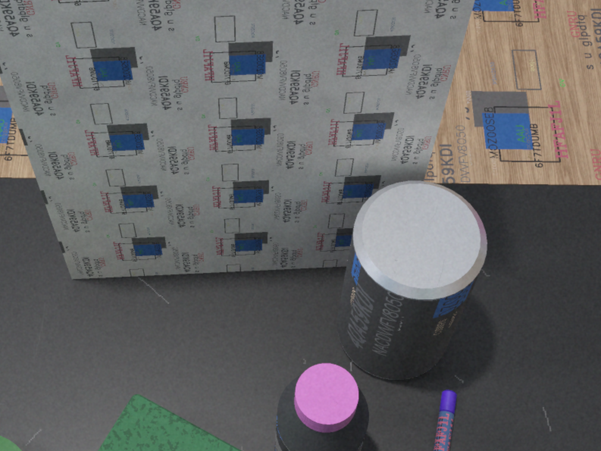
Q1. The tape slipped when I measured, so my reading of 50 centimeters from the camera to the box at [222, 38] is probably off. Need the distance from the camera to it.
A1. 43.7 centimeters

